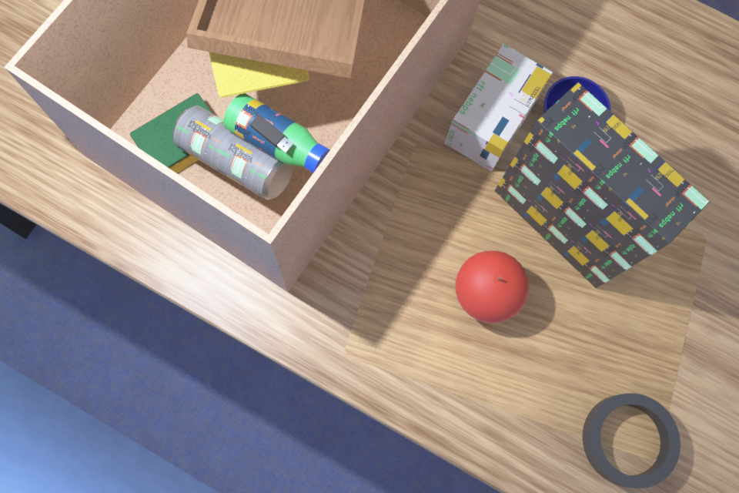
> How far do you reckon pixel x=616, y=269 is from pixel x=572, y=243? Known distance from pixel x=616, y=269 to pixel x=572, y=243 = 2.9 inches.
2.9 inches
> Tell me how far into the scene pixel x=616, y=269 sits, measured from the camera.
39 inches
